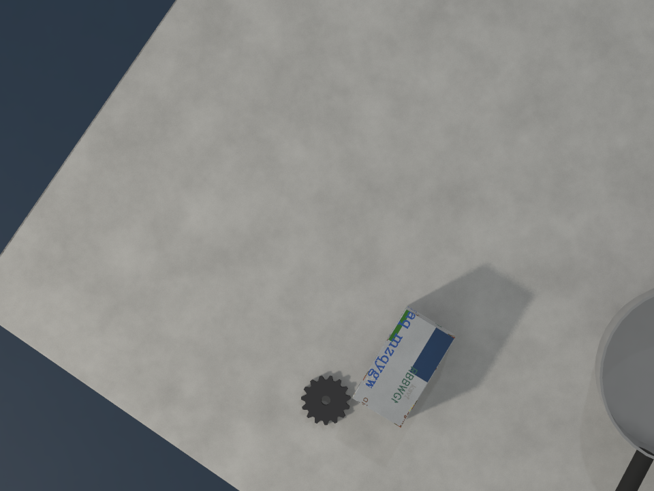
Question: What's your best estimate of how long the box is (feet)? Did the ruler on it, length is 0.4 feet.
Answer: You said it's 0.4 feet.

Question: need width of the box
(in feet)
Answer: 0.2 feet wide.

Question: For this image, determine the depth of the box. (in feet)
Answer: The camera is 8.4 feet from the box.

